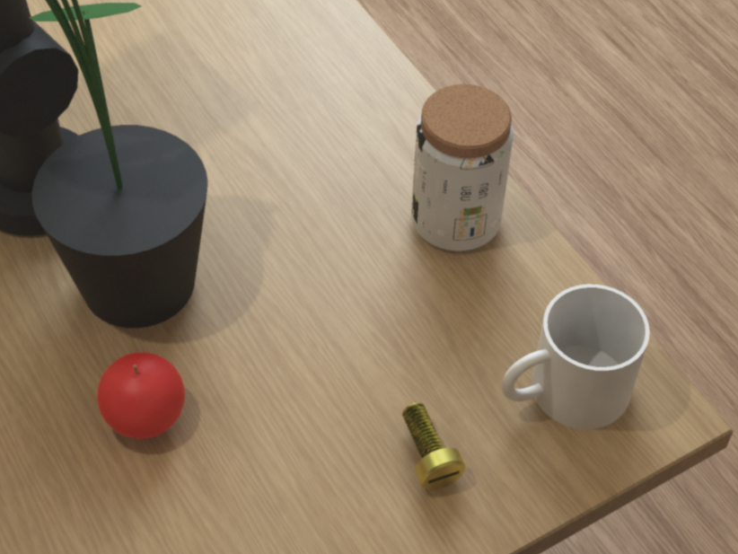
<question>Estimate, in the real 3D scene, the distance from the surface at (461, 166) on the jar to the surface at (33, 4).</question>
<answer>about 53.9 cm</answer>
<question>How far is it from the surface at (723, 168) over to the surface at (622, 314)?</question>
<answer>about 130.9 cm</answer>
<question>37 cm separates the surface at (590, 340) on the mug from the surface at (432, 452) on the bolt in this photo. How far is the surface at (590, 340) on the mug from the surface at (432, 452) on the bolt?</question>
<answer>37 cm</answer>
